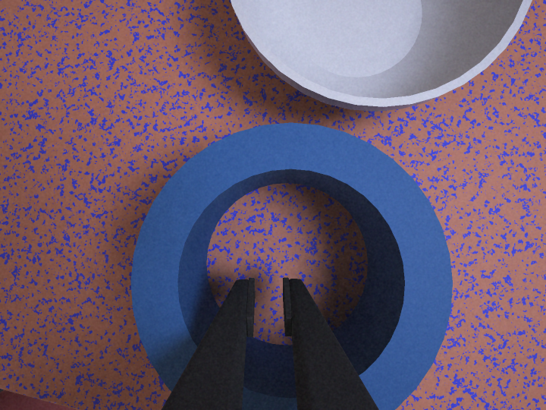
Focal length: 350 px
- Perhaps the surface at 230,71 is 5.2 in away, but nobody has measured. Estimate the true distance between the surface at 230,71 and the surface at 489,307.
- 6.5 in.
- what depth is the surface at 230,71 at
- 6.6 in.
